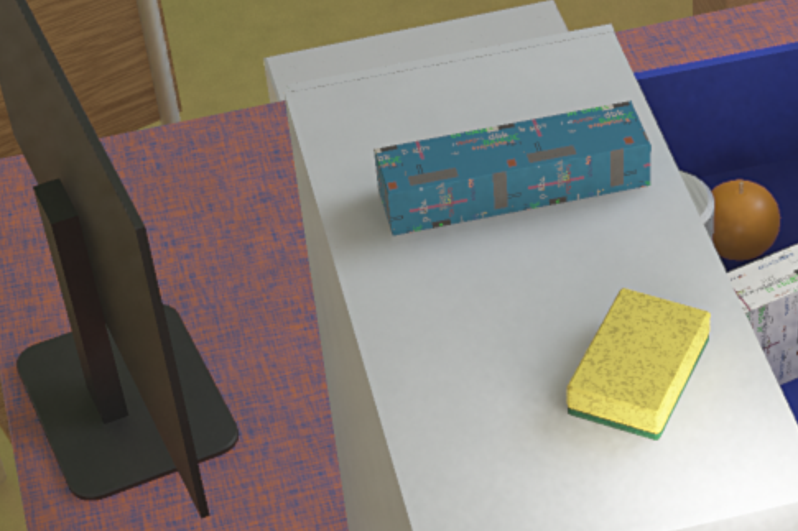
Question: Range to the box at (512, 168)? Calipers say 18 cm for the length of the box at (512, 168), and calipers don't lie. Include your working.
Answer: Actual size: about 18.0 cm (your figure)
Edges: (379, 193), (648, 140)
Apparent size = sqrt((648 - 379)^2 + (193 - 140)^2) = 274 px
Focal length: about 2140 px
Depth = focal length * actual size / apparent size = 2140 * 18.0 / 274 = 140.6 cm
